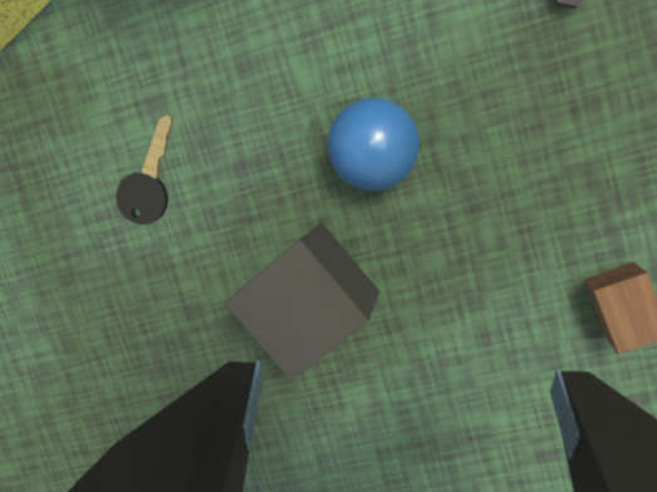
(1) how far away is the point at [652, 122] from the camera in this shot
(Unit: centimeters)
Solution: 21.4
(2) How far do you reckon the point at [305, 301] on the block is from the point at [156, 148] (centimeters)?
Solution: 9.5
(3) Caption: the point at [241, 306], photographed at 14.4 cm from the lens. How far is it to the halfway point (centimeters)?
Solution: 7.2
